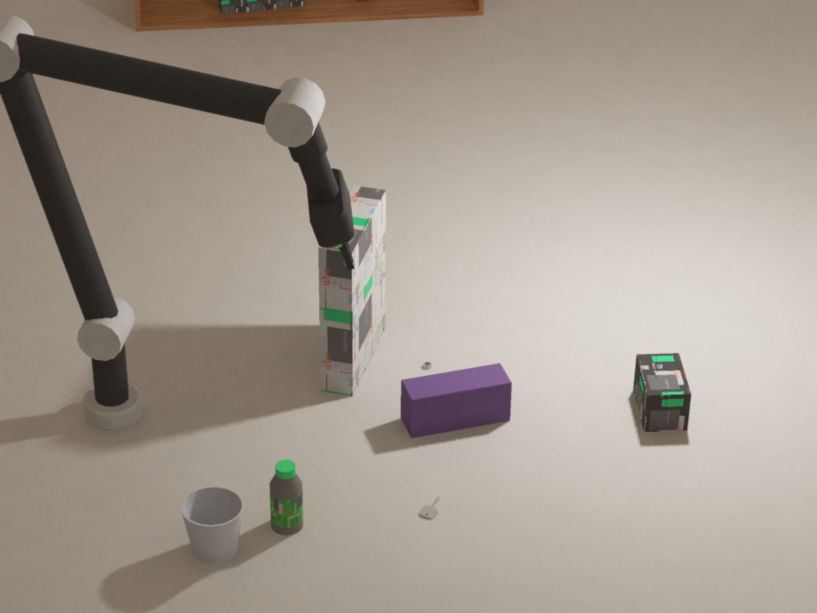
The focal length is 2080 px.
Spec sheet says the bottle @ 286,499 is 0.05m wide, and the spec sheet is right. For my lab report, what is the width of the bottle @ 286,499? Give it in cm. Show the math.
Physical size = 5.0 cm (your figure)
So the width is 5.0 cm.
